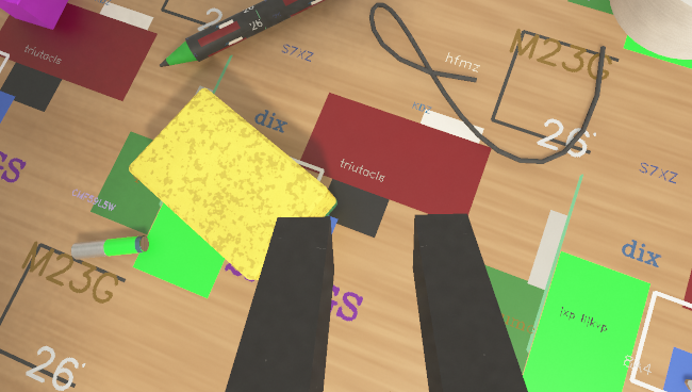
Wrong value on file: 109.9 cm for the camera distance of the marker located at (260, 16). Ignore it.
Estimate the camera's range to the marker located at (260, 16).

Around 30.8 cm.

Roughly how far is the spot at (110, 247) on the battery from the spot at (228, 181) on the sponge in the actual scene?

9.5 cm

